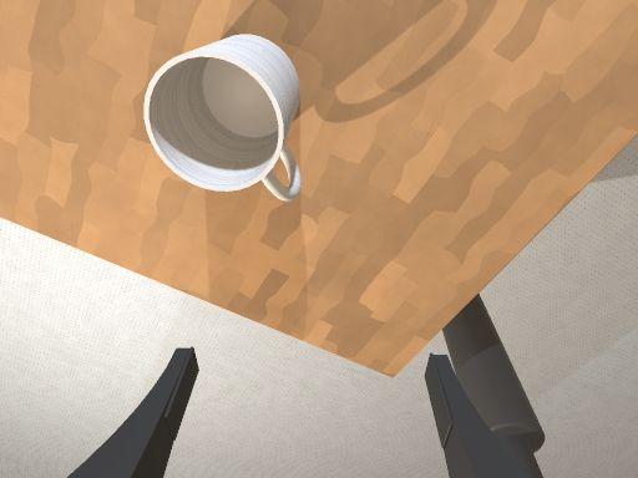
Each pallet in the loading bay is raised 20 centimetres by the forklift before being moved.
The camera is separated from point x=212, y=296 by 44.6 centimetres.
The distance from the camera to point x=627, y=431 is 174.3 centimetres.
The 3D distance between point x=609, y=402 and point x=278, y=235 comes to 191.6 centimetres.
